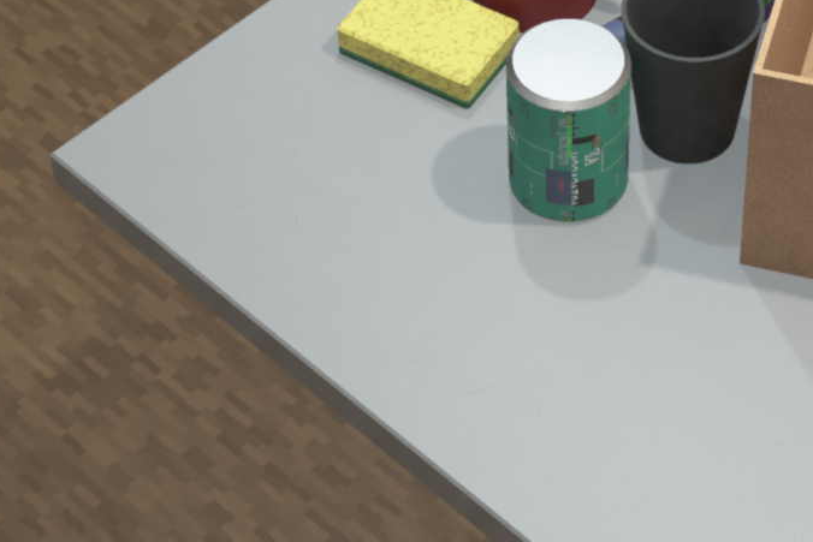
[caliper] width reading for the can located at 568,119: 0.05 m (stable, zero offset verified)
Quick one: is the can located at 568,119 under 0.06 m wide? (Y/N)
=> Y
